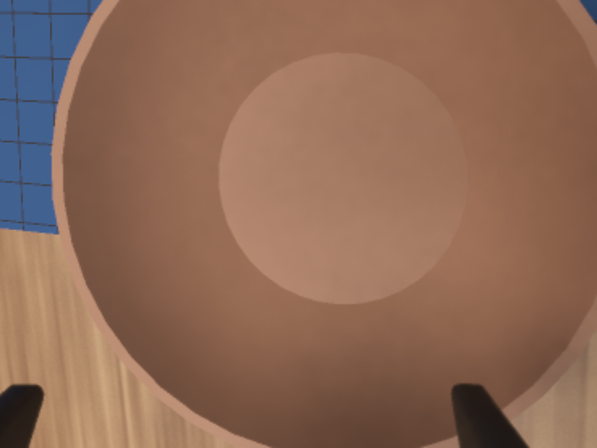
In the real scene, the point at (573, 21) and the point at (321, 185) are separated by 7 cm, point to point.
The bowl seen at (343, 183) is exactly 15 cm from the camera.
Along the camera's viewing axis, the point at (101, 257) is 14 cm out.
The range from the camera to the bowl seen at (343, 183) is 15 cm.
